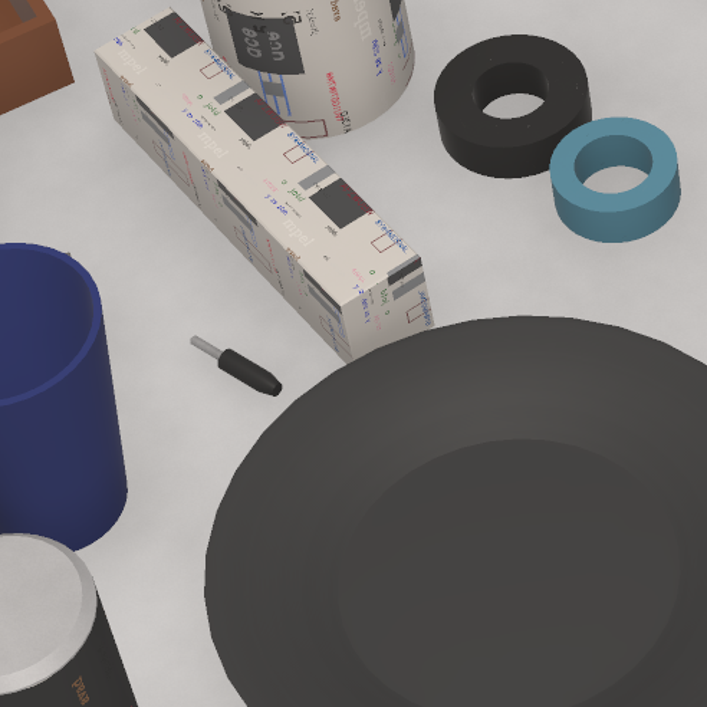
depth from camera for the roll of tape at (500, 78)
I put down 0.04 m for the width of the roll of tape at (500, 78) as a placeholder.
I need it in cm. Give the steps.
Physical size ≈ 6.3 cm
Edge pixels: (437, 119), (588, 94)
Size in the image = √((588 - 437)² + (119 - 94)²) = 153 px
Focal length ≈ 3460 px
Depth = focal length · physical size / size in the image = 3460 · 6.3 / 153 = 142.5 cm
